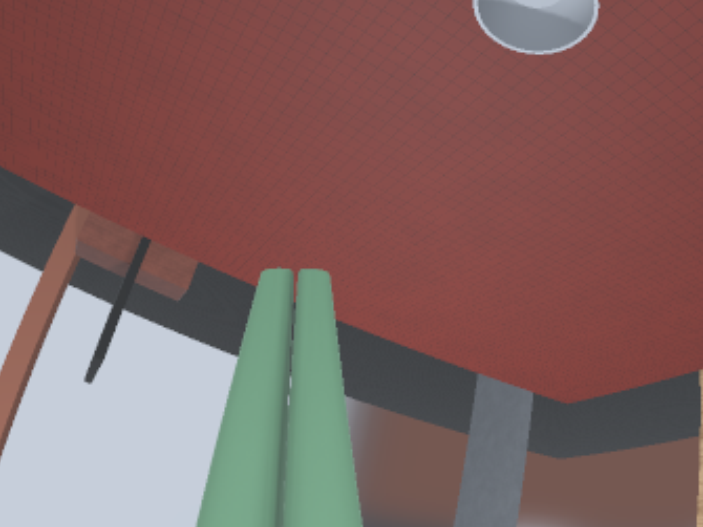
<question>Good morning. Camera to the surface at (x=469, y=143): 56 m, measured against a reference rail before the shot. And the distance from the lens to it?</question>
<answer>56 m can't be right. It looks like about 56.2 cm.</answer>
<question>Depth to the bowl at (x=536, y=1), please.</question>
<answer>roughly 39.5 cm</answer>
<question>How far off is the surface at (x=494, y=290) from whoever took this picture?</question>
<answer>roughly 82.1 cm</answer>
